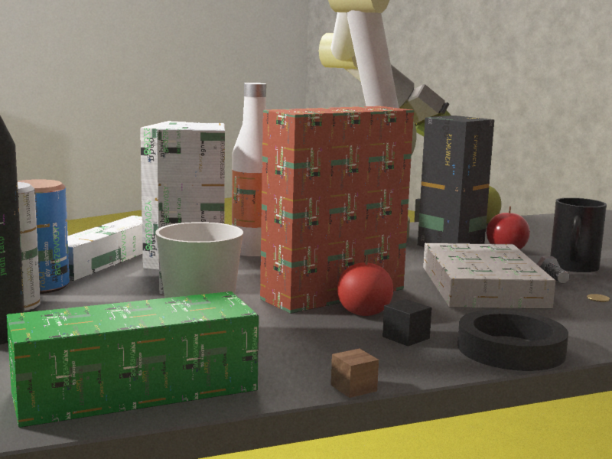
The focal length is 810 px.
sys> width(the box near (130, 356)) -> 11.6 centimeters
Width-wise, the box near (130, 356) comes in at 11.6 centimeters.
